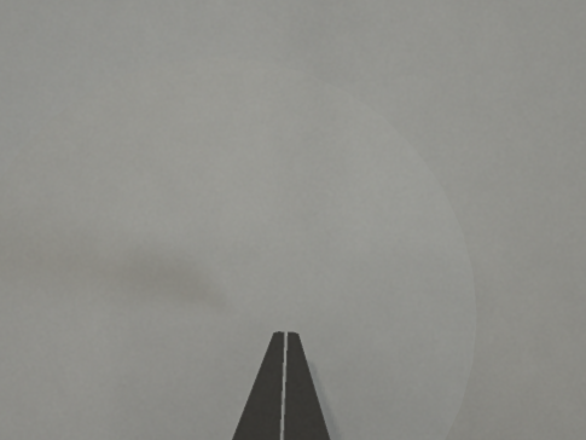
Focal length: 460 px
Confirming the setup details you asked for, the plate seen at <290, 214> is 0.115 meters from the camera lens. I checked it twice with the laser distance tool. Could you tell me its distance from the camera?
0.115 meters
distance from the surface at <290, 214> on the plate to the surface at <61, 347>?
~0.066 meters
